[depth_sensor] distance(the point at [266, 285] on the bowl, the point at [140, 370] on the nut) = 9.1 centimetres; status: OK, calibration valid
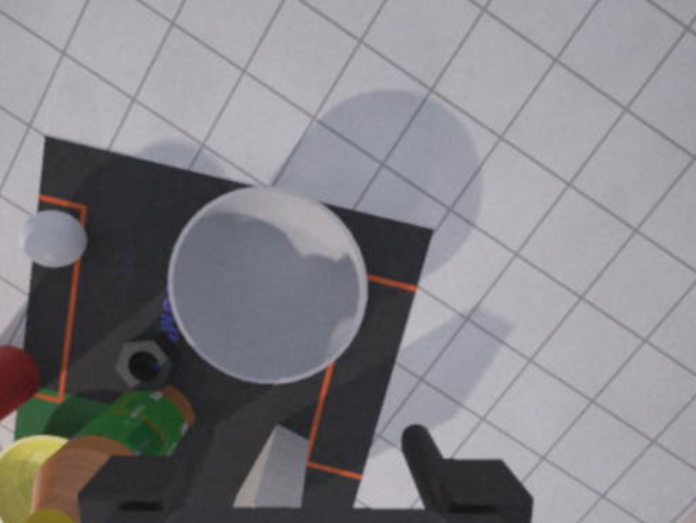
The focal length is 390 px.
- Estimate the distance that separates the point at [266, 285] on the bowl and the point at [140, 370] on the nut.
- 9.1 centimetres
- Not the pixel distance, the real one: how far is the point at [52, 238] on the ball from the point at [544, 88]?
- about 26 centimetres
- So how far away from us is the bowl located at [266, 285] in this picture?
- about 21.6 centimetres
